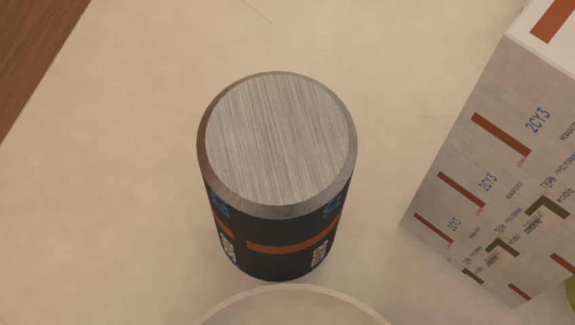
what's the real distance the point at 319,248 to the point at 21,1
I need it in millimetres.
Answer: 332
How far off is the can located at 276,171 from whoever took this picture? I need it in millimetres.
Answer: 273
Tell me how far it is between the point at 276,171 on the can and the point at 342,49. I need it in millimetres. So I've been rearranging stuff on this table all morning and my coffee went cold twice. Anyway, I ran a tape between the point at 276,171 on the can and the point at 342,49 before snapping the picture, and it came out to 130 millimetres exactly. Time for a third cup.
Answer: 130
